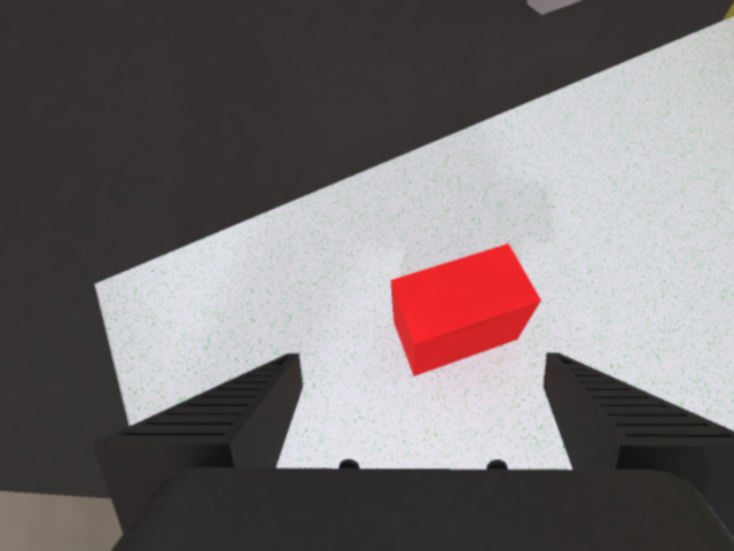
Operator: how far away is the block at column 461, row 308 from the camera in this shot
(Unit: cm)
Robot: Approximately 25.1 centimetres
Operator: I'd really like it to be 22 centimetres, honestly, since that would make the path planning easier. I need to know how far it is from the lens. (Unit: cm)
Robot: Approximately 25.1 centimetres
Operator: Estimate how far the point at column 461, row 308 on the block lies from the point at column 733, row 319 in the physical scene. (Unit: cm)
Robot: Approximately 22.9 centimetres
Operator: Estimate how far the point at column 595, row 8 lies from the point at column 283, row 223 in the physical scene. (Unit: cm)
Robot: Approximately 206.8 centimetres
